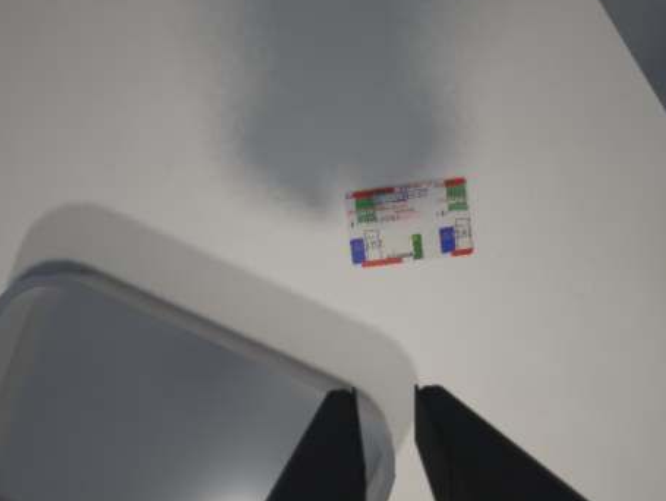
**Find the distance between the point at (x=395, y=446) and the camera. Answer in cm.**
29.2cm.

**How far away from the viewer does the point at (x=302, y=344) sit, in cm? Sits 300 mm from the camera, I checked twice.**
Using the given value, 30cm.

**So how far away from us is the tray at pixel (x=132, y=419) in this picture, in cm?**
The depth is 30.9cm.

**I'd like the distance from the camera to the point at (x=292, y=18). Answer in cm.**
The depth is 28.3cm.

